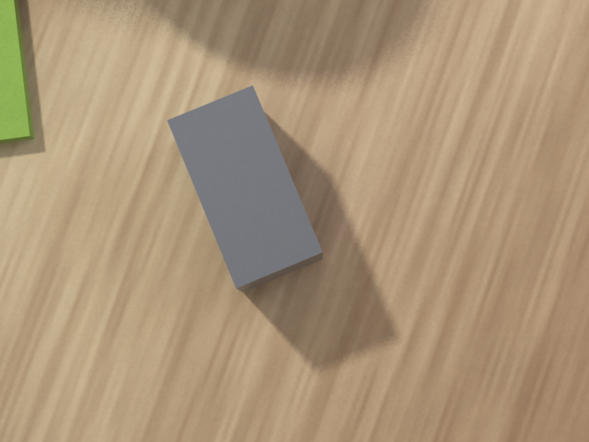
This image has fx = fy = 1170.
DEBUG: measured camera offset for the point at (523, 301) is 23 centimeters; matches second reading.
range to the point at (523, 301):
23 centimeters
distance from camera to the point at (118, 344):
23 centimeters
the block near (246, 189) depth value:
21 centimeters
